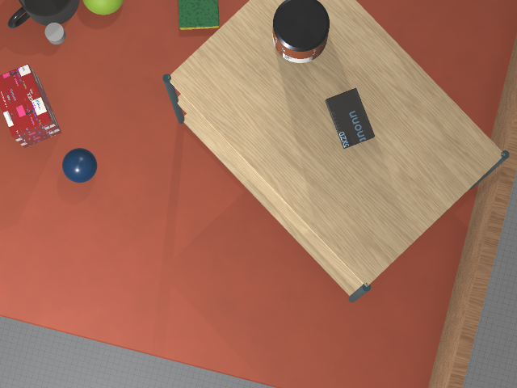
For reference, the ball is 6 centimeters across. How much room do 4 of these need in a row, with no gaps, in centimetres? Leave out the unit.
24

